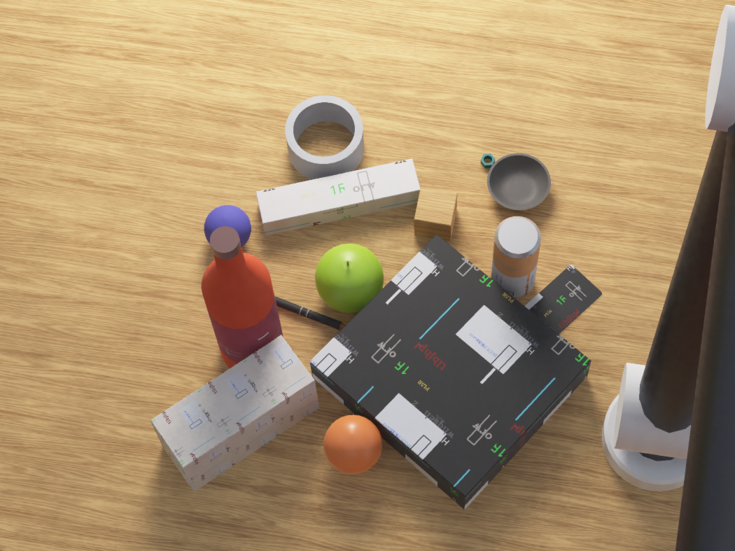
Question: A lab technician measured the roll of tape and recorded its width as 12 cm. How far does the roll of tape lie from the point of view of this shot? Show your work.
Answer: True size ≈ 12.0 cm (given)
Opposite edges: (287, 143), (363, 127)
Size in the image = √((363 - 287)² + (143 - 127)²) = 78 px
Focal length ≈ 1670 px
Distance from the camera = focal length · true size / size in the image = 1670 · 12.0 / 78 = 256.9 cm
